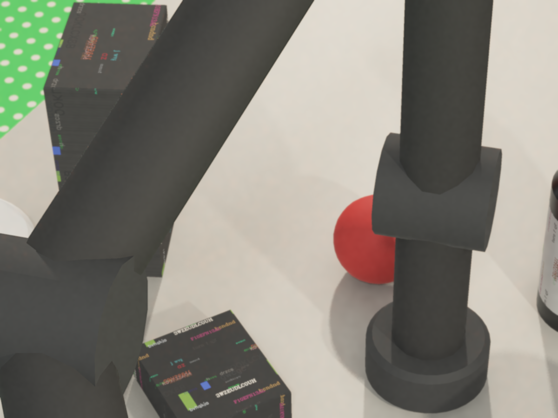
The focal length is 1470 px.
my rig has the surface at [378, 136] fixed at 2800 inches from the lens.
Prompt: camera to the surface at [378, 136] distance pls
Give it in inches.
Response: It looks closer to 45.4 inches, so I'd double-check that 2800 inches.

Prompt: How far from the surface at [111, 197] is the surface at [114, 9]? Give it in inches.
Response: 17.6 inches

